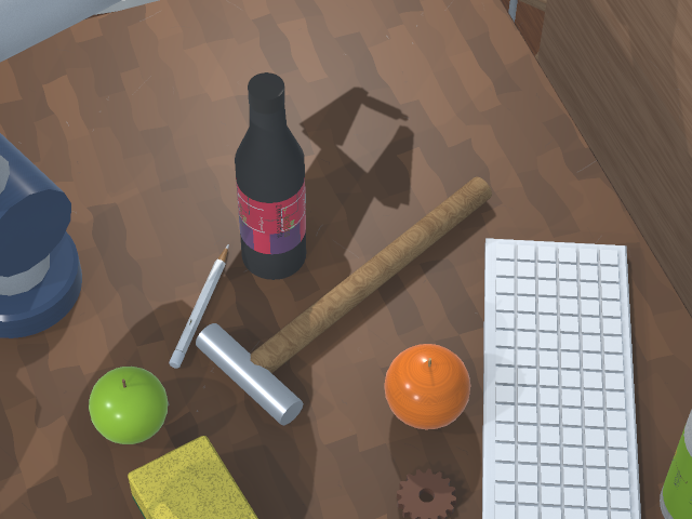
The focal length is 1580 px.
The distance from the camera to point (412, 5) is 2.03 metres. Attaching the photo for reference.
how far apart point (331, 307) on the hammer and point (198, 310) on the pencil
0.15 metres.
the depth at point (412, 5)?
2.03 metres.
